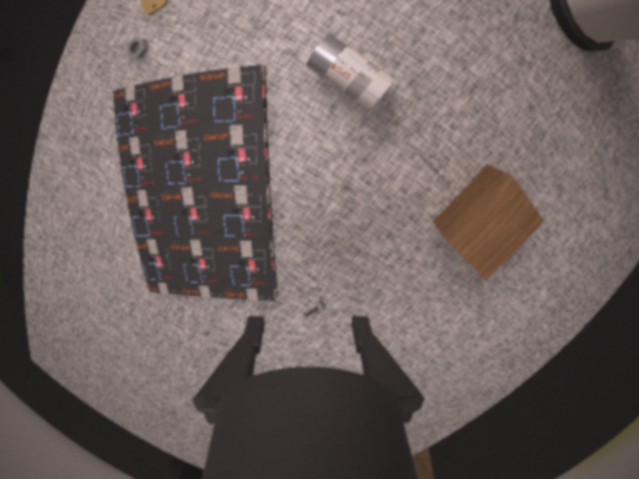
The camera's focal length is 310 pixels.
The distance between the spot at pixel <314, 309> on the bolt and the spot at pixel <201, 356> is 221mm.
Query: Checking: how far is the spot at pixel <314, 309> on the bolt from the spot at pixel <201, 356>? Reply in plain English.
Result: 221mm
